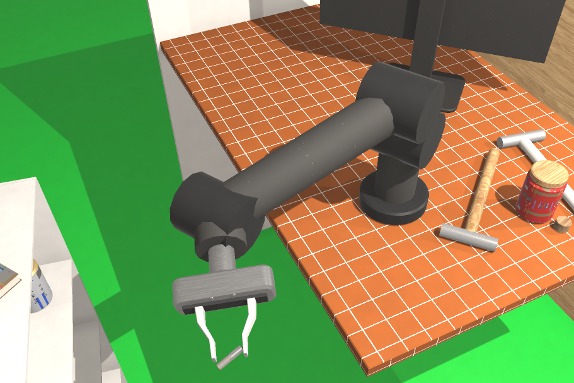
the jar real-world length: 12.8 centimeters
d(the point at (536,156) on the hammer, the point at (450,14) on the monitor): 38.7 centimeters
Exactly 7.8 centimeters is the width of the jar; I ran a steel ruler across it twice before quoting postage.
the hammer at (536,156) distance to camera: 137.7 centimeters
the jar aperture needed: 7.8 centimeters
